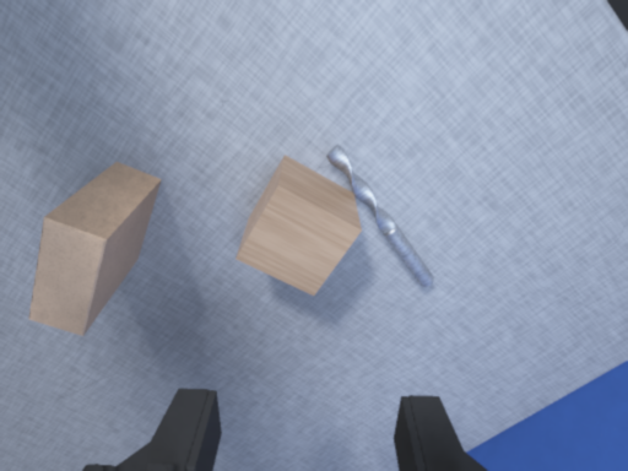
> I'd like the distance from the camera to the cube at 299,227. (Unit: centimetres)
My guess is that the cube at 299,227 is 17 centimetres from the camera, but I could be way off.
20.7
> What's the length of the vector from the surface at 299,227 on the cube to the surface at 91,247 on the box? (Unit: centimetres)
9.6
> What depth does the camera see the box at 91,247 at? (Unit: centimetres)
18.2
